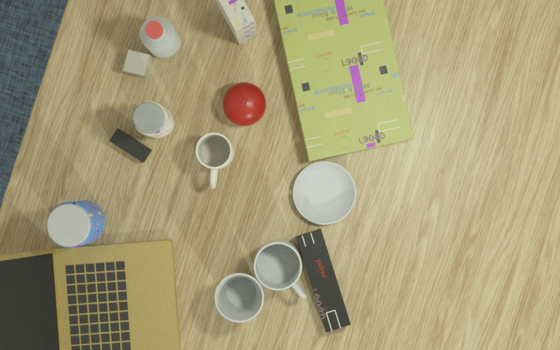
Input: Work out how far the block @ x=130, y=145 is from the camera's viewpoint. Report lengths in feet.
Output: ~6 feet.
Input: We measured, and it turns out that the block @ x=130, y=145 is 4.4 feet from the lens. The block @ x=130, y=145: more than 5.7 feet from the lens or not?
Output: No.
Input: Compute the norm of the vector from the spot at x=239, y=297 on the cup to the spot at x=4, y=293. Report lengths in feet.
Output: ~1 foot.
